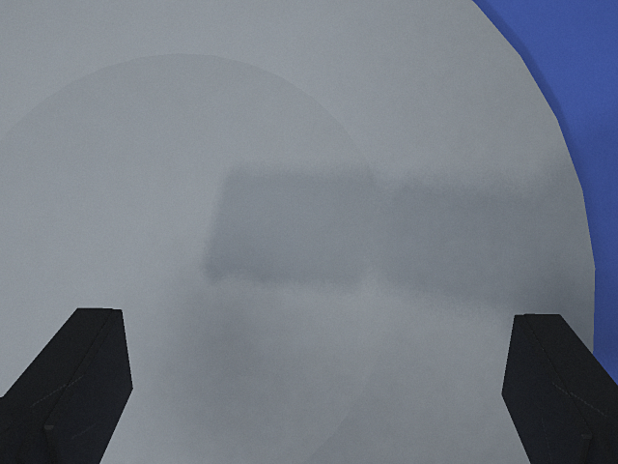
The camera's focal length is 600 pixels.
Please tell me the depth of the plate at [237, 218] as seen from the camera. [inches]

Around 7.8 inches

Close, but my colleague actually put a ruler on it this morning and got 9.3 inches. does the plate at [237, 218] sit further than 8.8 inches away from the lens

Yep

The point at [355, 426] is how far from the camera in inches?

Around 8.4 inches

